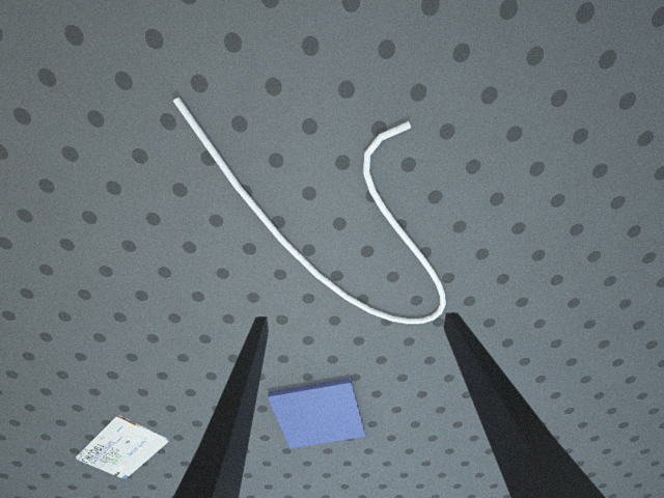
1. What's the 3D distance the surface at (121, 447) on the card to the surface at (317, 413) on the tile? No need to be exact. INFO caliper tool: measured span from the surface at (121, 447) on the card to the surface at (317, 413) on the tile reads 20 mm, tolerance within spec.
I think there's been a mix-up: it looks like 20 centimeters, not 20 mm.
